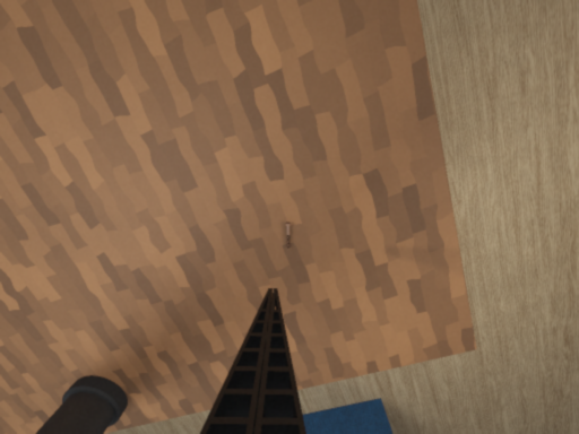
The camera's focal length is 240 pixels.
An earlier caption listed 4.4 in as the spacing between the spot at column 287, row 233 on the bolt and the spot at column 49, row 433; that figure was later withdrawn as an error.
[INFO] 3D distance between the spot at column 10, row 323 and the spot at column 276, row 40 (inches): 20.5
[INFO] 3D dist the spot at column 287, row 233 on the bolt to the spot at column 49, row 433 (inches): 15.6
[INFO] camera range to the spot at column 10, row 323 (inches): 13.6
